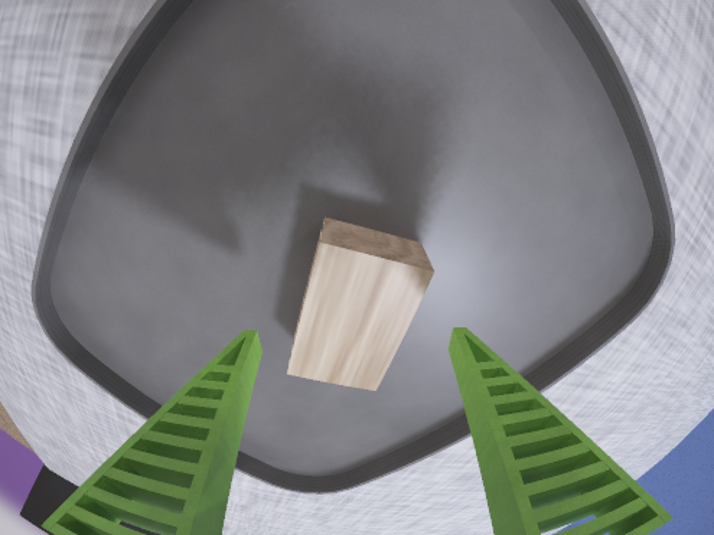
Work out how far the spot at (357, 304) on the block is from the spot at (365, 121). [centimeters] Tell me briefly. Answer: 6.1 cm
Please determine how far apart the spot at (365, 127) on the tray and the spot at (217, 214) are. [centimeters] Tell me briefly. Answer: About 6.2 cm, straight-line.
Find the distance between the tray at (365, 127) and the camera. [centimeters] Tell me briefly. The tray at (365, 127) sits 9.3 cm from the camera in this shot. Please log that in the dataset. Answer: I'll go with the given 9.3 cm.
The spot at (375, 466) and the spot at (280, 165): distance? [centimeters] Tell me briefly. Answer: I get 17.8 cm.
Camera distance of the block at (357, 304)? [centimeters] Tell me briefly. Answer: 10 cm from the camera.
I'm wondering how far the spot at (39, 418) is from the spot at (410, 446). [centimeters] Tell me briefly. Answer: I get 35.1 cm.
